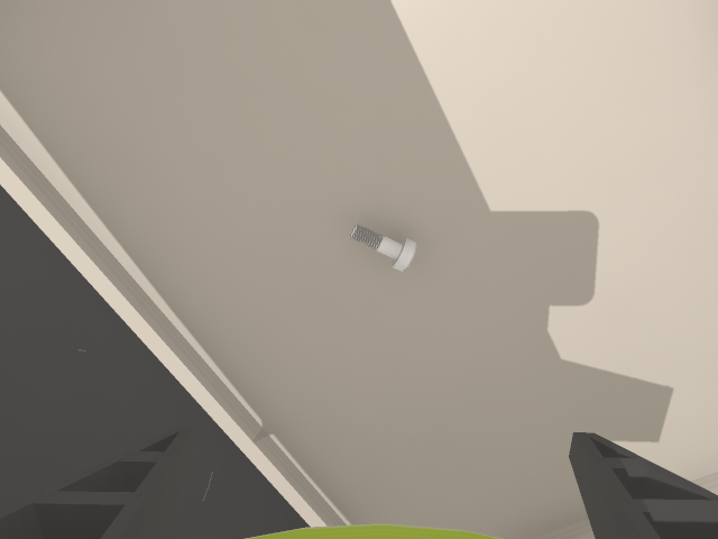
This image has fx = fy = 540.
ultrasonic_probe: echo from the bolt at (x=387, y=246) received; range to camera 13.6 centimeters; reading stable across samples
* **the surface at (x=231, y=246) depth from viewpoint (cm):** 14.6
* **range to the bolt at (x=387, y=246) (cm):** 13.6
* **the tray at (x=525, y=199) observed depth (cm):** 13.4
